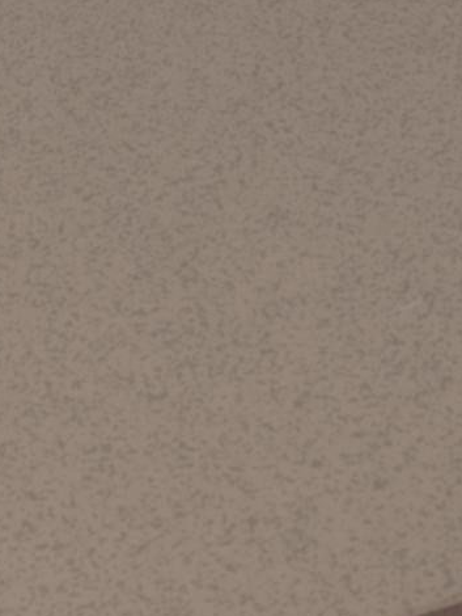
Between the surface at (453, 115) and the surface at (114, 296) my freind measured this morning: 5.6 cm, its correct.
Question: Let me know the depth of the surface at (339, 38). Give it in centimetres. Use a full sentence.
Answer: The camera sees the surface at (339, 38) at a depth of 31.2 cm.

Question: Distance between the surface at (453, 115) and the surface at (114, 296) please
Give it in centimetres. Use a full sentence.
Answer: The straight-line distance between the surface at (453, 115) and the surface at (114, 296) is 5.6 cm.

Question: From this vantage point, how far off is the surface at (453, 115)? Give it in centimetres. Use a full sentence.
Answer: The camera sees the surface at (453, 115) at a depth of 29.6 cm.

